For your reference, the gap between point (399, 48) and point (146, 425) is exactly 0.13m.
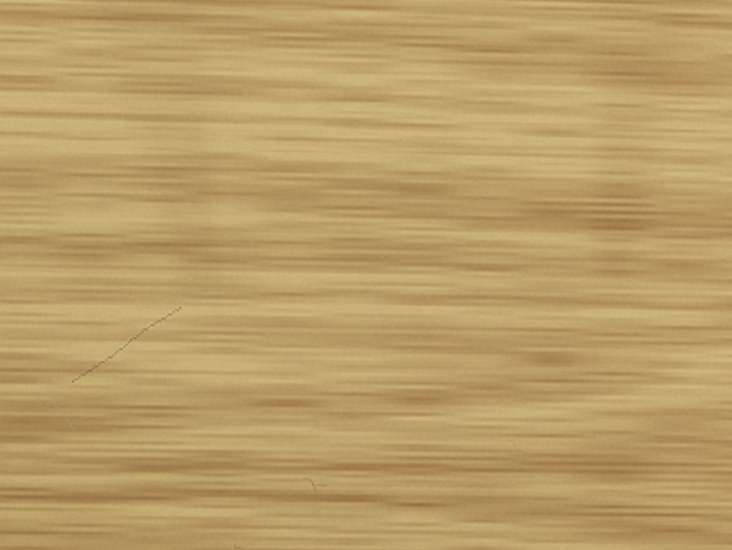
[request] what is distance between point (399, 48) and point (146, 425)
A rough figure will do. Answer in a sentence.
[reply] It comes to 0.13m.
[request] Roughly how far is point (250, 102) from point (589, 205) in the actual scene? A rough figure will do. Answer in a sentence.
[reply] It comes to 0.1m.
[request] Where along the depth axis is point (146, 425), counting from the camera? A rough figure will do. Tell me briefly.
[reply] Depth: 0.19m.
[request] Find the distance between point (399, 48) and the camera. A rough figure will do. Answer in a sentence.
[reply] The camera is 0.19m from point (399, 48).
